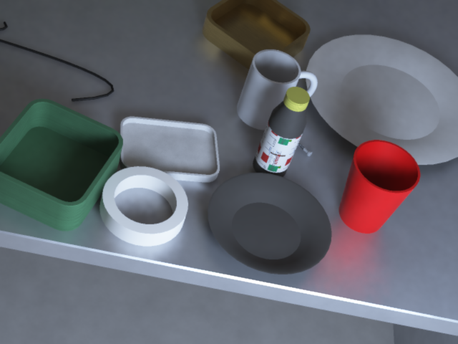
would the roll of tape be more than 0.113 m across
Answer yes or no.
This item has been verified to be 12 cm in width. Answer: yes
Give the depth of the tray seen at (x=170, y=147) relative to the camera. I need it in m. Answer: That's 1.507 m.
